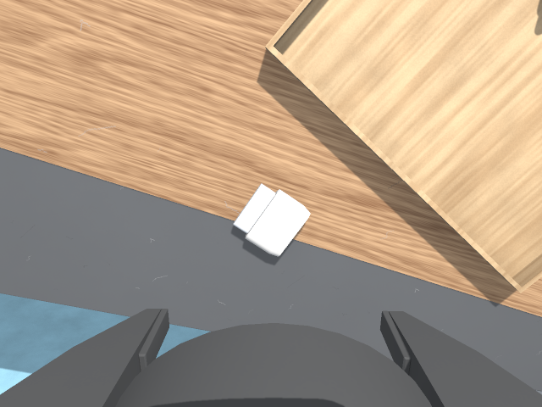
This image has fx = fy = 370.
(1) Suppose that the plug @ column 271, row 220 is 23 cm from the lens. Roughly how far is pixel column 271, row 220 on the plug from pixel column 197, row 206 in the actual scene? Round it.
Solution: 5 cm
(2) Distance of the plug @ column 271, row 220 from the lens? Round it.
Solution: 23 cm
